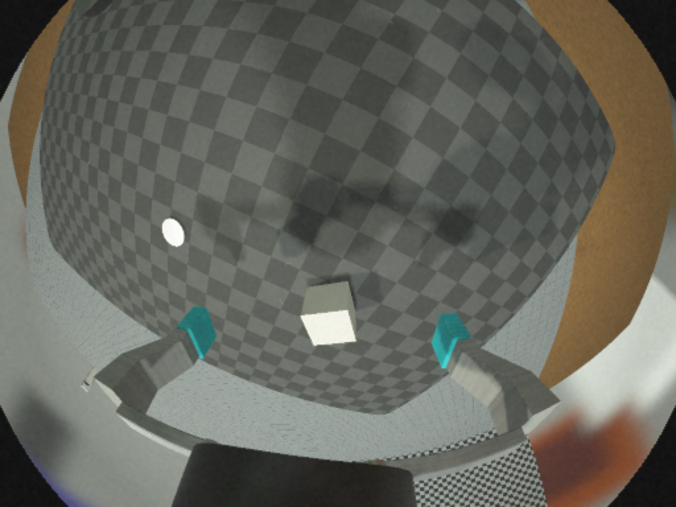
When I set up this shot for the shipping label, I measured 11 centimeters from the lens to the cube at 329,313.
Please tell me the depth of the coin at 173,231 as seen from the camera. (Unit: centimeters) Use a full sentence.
The camera is separated from the coin at 173,231 by 11.7 centimeters.
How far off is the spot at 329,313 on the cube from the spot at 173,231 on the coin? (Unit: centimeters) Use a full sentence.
Measured point to point, the spot at 173,231 on the coin and the spot at 329,313 on the cube are 10.6 centimeters apart.
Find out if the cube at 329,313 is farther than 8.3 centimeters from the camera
yes
